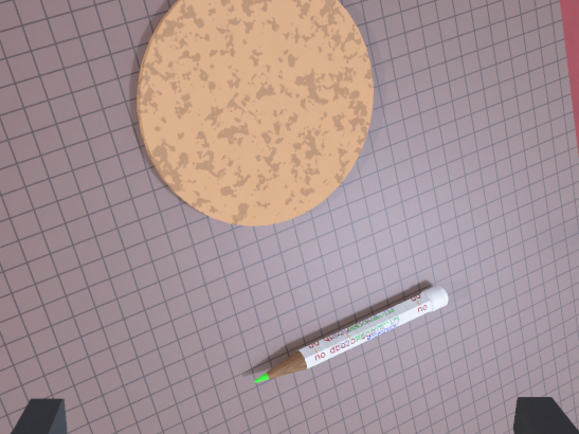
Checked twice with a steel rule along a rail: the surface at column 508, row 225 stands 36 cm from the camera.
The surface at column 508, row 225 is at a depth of 36 cm.
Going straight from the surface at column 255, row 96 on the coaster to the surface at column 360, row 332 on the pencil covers 10.9 cm.
